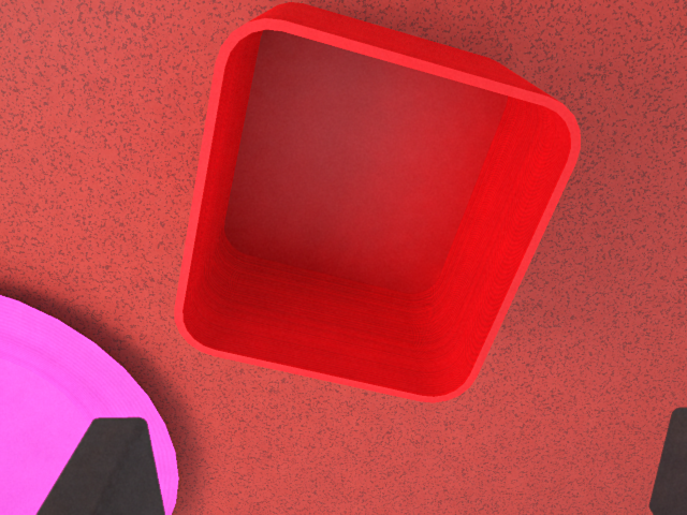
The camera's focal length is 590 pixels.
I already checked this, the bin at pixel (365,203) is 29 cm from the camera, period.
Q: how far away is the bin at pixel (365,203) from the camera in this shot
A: 29 cm
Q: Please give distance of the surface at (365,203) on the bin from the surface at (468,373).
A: 10 cm
